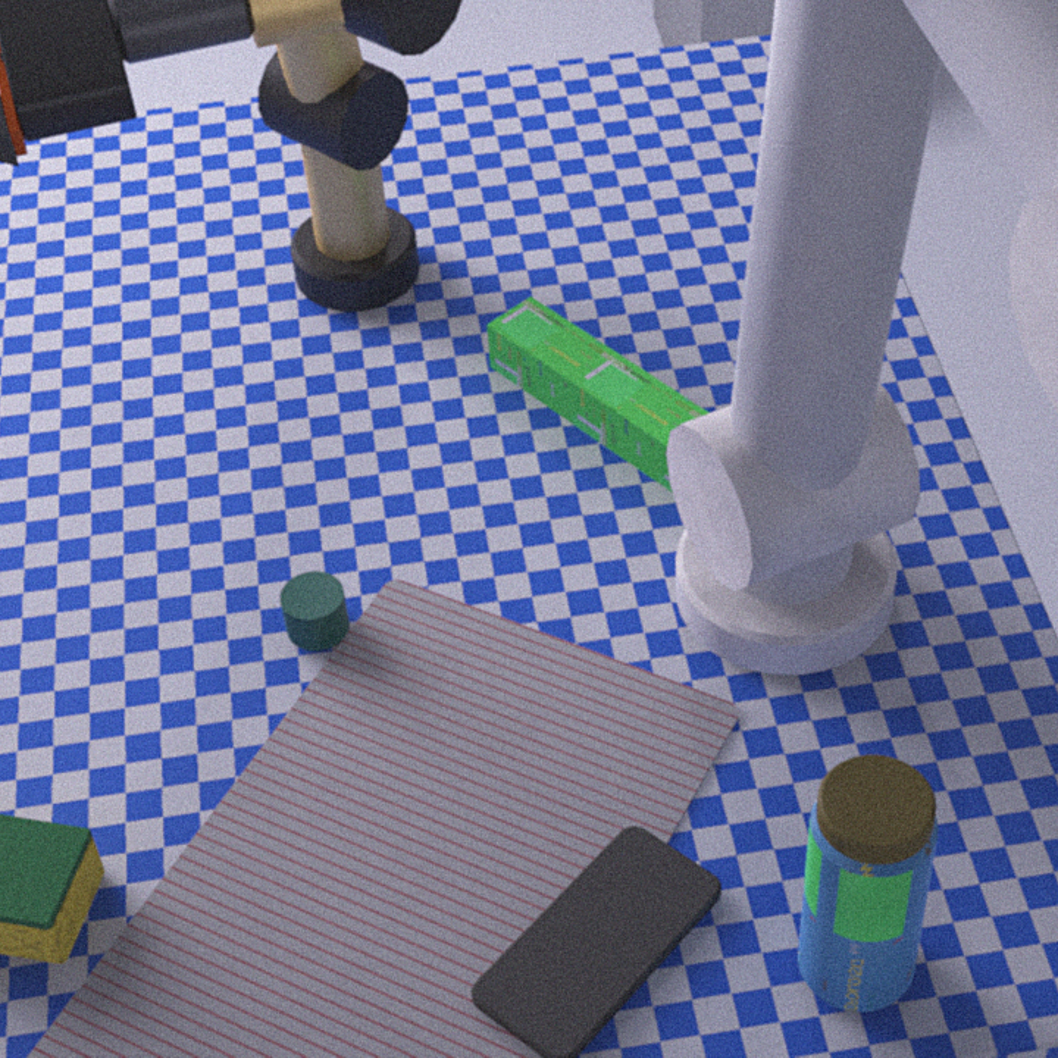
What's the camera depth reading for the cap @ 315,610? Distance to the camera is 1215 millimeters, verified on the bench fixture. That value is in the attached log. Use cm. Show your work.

Depth ~ 121.5 cm (your figure)
No estimate is needed, so the answer is 121.5 cm.
